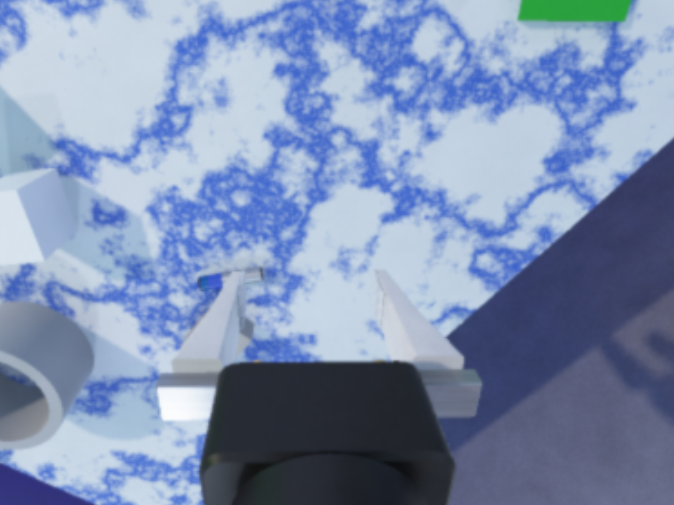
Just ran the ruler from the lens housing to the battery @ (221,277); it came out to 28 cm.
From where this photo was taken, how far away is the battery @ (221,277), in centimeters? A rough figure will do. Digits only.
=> 28
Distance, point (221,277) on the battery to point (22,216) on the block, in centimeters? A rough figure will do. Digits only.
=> 12
